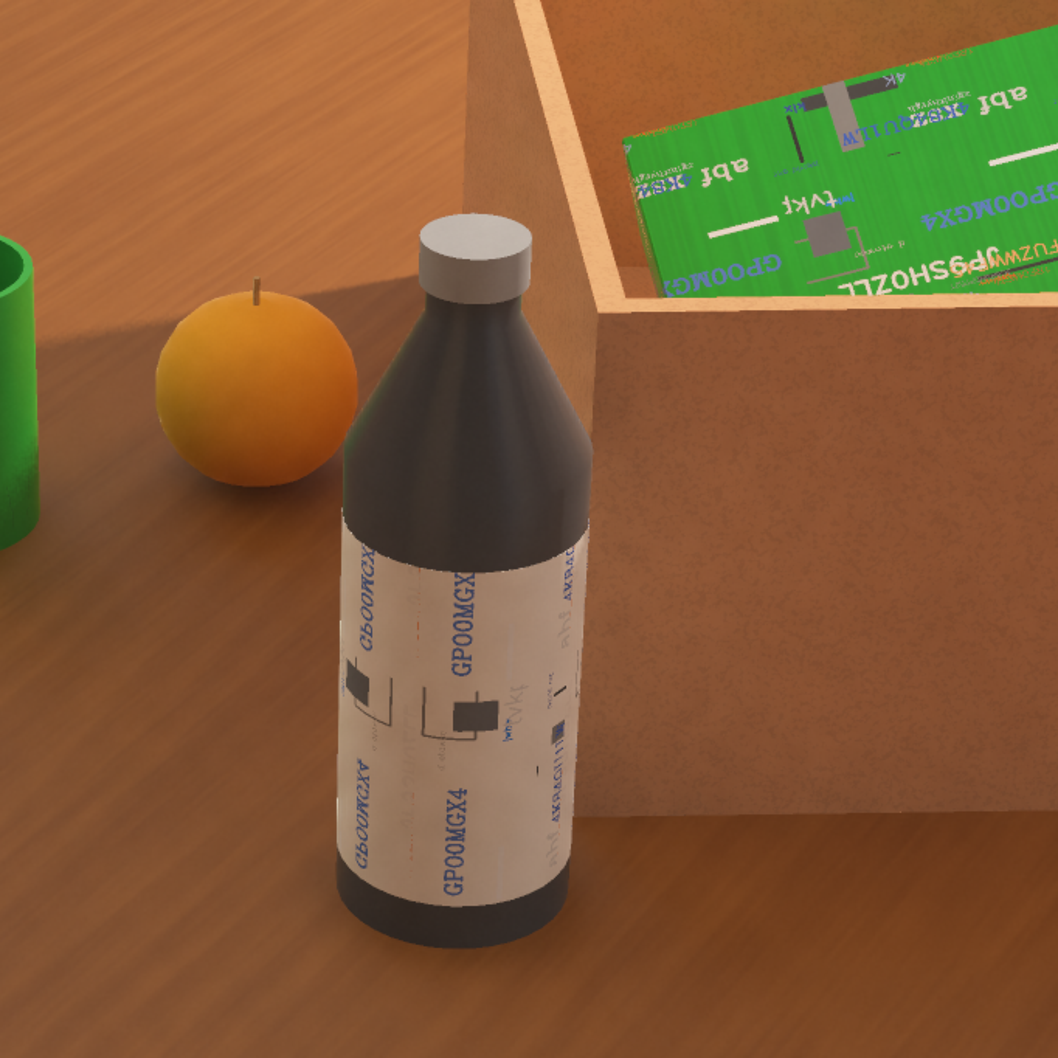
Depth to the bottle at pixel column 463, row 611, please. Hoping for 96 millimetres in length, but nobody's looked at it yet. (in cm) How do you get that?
Real size ~ 21.5 cm
Edge pixels: (456, 948), (473, 215)
Apparent size = sqrt((473 - 456)**2 + (948 - 215)**2) = 733 px
Focal length ~ 3610 px
Distance from the camera = focal length * real size / apparent size = 3610 * 21.5 / 733 = 105.9 cm
